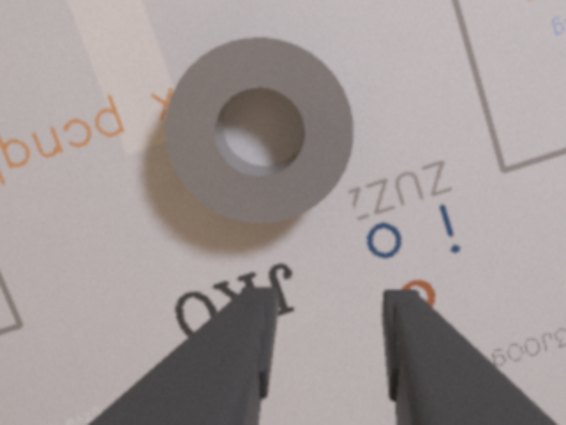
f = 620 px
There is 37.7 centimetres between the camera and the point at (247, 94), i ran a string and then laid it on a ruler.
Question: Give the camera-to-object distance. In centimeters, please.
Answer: 37.7 centimeters

